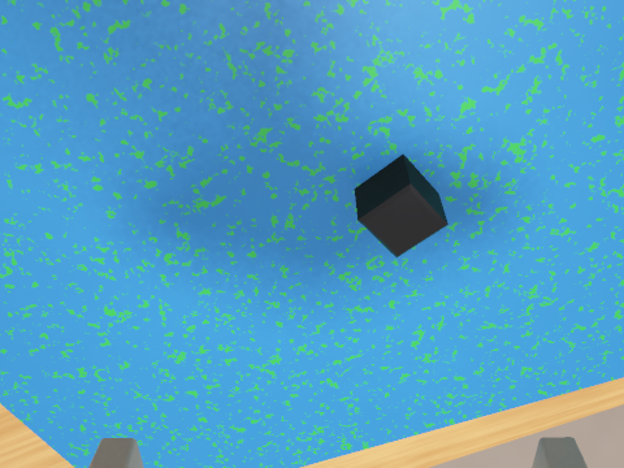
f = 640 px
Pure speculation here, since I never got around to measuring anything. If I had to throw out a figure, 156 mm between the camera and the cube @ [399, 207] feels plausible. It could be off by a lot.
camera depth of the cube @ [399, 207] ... 207 mm
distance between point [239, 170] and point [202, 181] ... 14 mm
